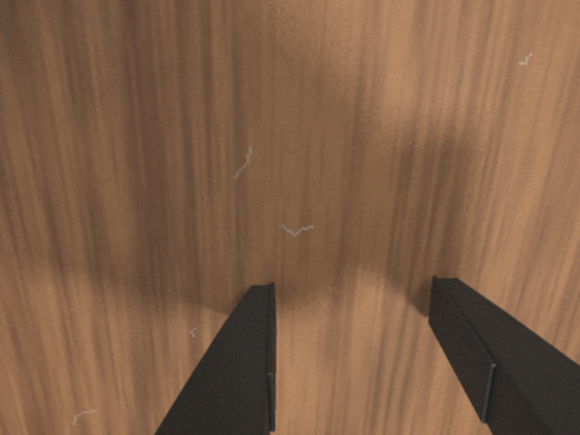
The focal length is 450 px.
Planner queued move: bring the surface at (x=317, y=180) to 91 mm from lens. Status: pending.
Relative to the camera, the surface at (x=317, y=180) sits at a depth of 106 mm.
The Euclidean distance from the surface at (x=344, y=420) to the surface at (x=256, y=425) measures 76 mm.
